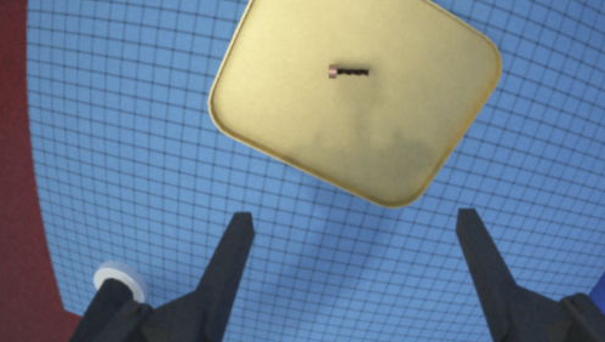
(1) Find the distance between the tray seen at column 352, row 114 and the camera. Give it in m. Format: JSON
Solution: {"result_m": 0.437}
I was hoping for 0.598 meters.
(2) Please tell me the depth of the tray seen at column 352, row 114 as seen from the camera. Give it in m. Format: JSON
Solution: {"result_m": 0.437}
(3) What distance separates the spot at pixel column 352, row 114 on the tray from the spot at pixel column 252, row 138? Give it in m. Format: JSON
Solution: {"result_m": 0.115}
